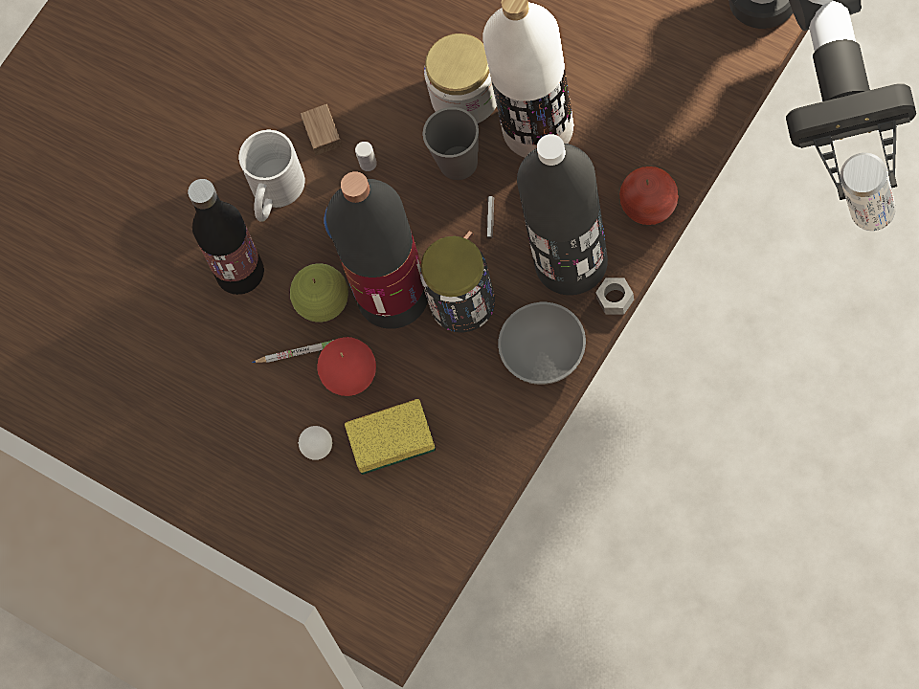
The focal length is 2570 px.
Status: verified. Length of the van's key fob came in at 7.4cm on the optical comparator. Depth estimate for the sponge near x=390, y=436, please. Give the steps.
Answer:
Real size ≈ 9.2 cm
Edge pixels: (352, 448), (427, 424)
Size in the image = √((427 - 352)² + (448 - 424)²) = 79 px
Depth = focal length × real size / size in the image = 2570 × 9.2 / 79 = 299.3 cm
